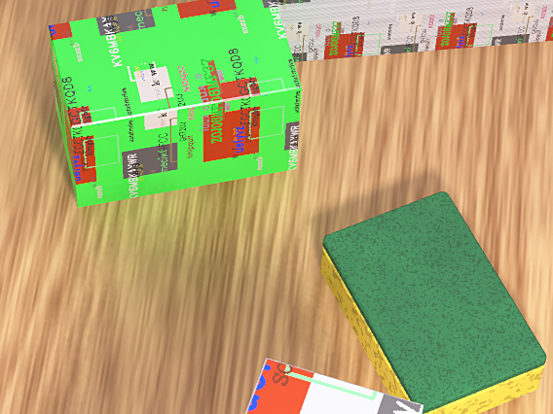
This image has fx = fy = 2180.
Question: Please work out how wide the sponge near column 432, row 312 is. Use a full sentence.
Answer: The sponge near column 432, row 312 has a width of 7.5 centimetres.

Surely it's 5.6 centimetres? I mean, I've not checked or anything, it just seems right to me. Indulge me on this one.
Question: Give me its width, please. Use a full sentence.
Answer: Edge to edge, the sponge near column 432, row 312 spans 7.5 centimetres.

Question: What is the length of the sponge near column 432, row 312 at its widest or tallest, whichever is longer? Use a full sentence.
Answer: The overall length of the sponge near column 432, row 312 works out to 11.1 centimetres.

